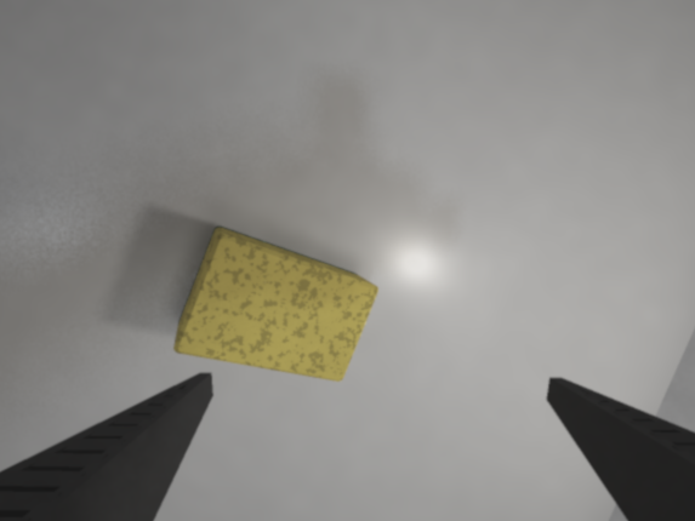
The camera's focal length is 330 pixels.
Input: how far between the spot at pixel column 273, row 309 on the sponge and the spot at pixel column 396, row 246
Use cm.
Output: 9.9 cm
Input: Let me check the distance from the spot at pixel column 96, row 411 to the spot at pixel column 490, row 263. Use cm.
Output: 27.3 cm
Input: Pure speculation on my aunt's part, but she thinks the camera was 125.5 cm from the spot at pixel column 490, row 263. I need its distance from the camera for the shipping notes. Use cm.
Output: 26.7 cm
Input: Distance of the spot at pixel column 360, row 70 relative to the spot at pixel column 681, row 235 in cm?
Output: 41.4 cm
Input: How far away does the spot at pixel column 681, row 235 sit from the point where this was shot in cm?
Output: 37 cm
